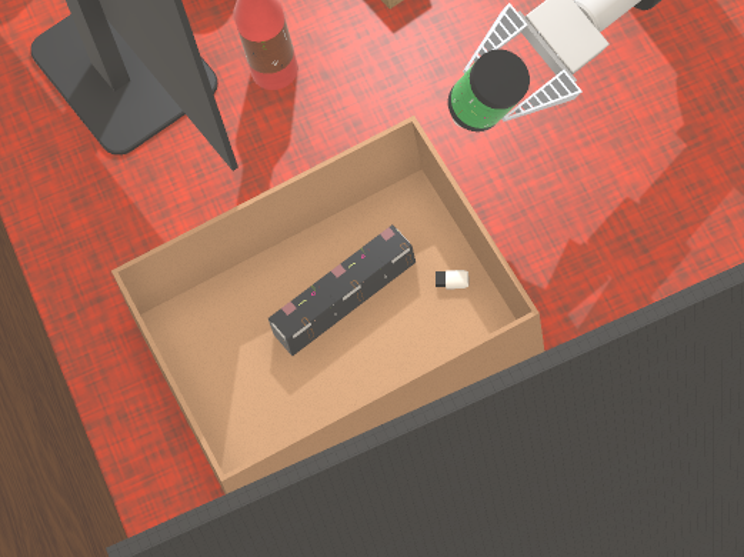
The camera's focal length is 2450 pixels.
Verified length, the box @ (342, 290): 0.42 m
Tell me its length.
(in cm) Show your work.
True size ≈ 42.0 cm (given)
Answer: 42.0 cm
